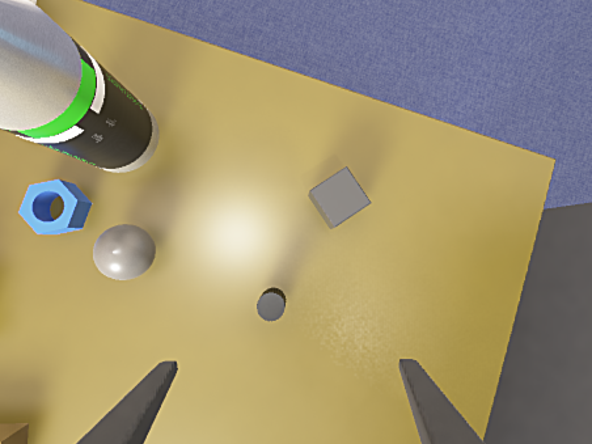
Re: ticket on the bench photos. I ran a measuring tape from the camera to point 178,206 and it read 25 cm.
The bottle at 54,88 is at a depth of 14.8 cm.
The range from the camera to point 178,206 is 25 cm.
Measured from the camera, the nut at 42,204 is 24.2 cm away.
